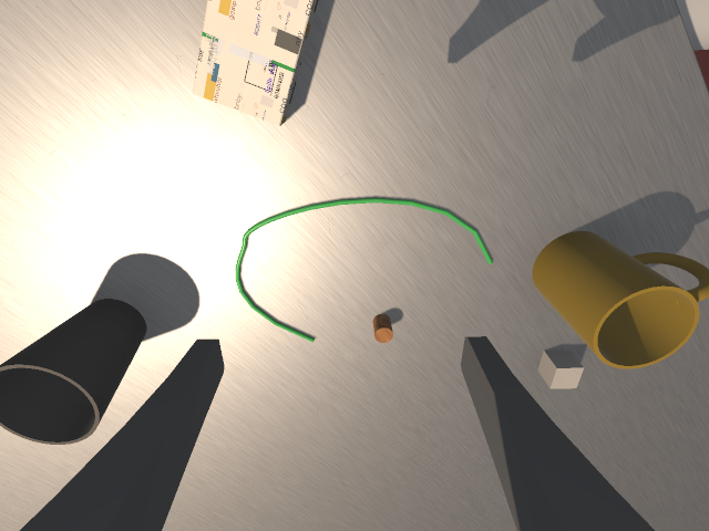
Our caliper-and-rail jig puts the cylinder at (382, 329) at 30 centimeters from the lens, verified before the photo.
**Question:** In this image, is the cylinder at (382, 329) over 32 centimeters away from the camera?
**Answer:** No.

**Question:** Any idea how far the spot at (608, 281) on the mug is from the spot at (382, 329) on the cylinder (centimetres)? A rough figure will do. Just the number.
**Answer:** 16

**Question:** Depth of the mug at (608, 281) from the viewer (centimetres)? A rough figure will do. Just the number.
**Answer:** 23

